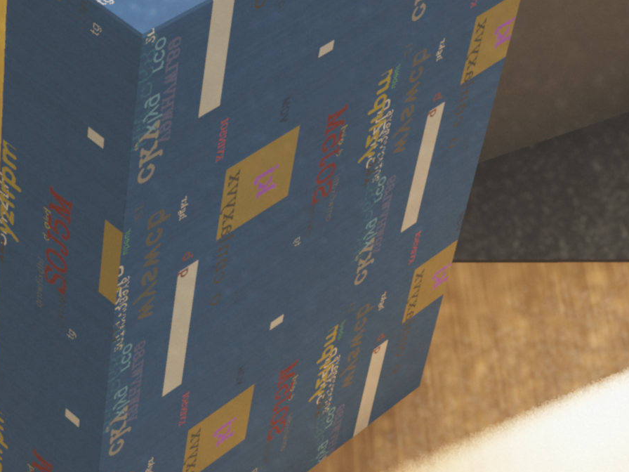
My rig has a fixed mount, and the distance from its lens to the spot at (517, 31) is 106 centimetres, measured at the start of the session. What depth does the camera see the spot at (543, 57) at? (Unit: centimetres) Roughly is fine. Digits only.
109
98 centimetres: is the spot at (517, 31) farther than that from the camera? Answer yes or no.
yes
